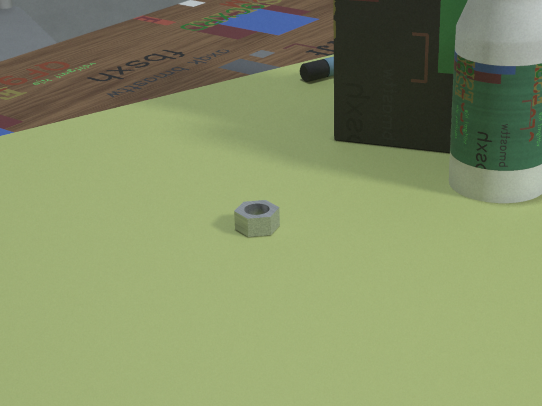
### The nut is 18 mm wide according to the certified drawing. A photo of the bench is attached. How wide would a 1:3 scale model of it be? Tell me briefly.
That would be 6 mm.

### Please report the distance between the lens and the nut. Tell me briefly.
The distance between the lens and the nut is 404 mm.

